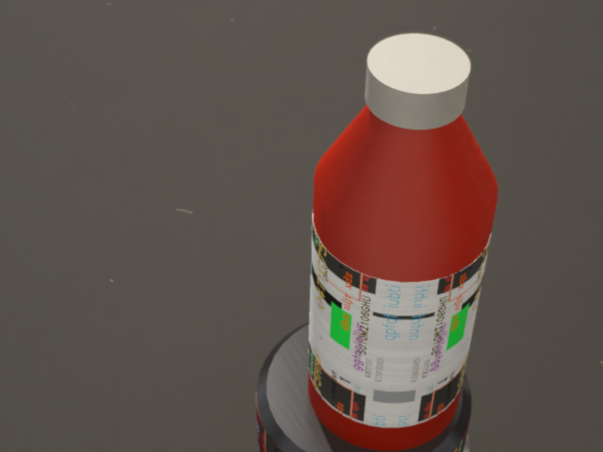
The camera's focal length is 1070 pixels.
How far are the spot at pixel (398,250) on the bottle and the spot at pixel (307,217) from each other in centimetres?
27 cm
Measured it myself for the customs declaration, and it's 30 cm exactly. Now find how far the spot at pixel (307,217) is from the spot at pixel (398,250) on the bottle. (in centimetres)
30 cm
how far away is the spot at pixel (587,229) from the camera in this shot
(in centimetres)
66 cm
